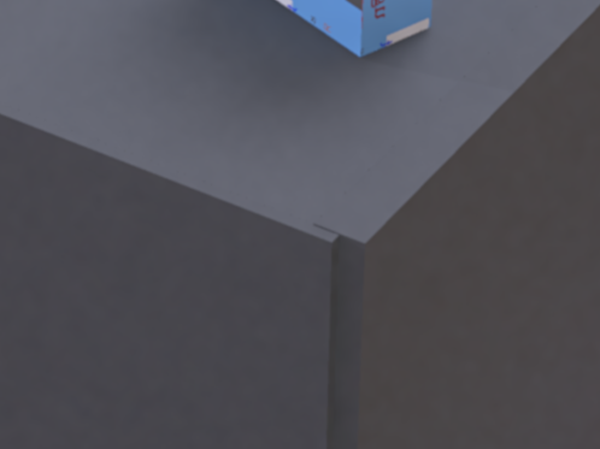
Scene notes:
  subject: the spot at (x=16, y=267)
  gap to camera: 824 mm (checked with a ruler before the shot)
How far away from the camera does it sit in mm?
824 mm
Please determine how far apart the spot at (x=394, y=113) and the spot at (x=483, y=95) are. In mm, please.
33 mm
